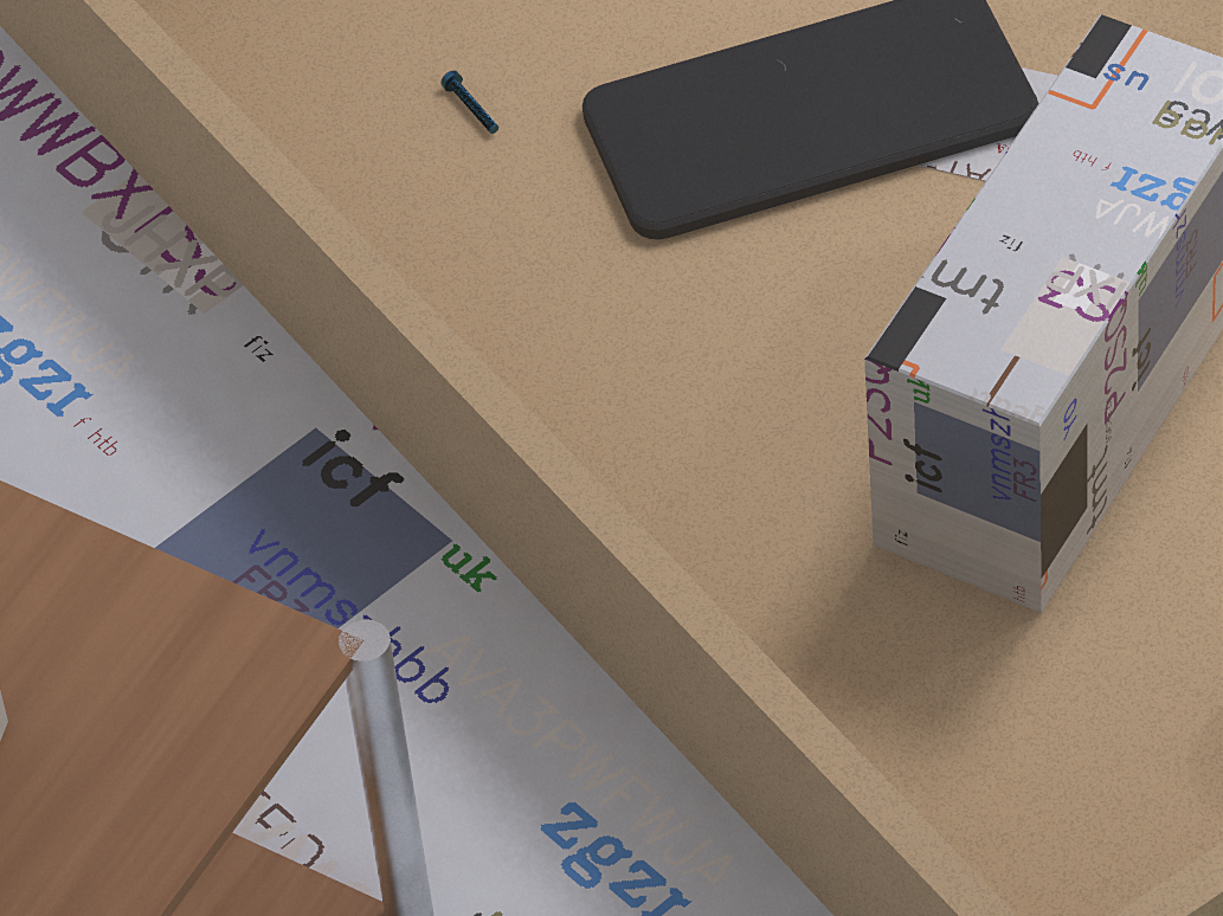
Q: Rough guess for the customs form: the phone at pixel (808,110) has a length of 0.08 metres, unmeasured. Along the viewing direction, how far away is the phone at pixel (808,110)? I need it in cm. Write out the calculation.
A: True size ~ 15.0 cm
Edge pixels: (606, 169), (1011, 51)
Size in the image = sqrt((1011 - 606)**2 + (169 - 51)**2) = 422 px
Focal length ~ 5590 px
Distance = focal length * true size / size in the image = 5590 * 15.0 / 422 = 198.7 cm
